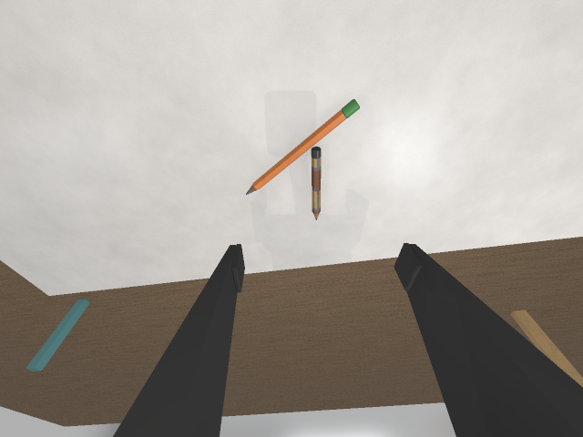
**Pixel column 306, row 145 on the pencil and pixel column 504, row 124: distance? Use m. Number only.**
0.18

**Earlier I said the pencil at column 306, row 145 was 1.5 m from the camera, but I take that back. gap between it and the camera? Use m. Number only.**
0.22

